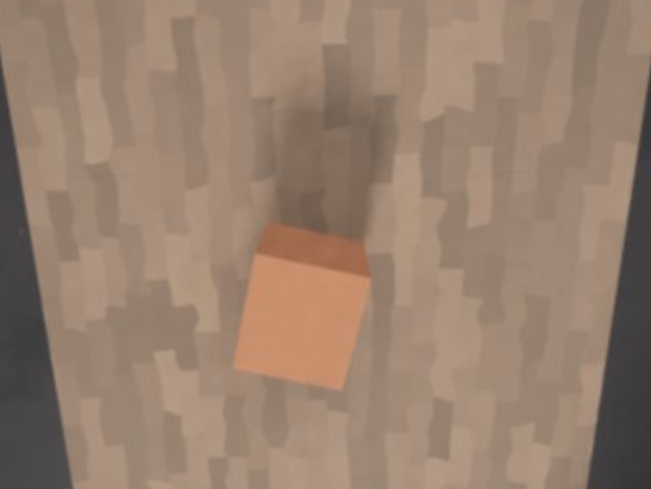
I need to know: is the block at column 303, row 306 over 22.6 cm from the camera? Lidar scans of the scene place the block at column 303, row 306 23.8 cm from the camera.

Yes

